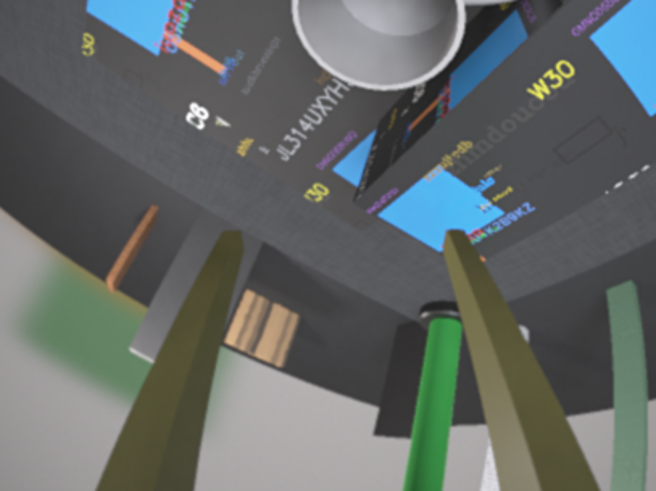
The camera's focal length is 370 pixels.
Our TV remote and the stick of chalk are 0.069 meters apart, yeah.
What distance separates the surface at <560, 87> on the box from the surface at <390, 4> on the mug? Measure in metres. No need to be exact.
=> 0.13
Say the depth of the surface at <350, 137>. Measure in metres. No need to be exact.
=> 0.32
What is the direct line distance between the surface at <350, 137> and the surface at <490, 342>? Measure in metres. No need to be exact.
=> 0.27
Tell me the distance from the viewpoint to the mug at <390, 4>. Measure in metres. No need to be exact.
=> 0.2
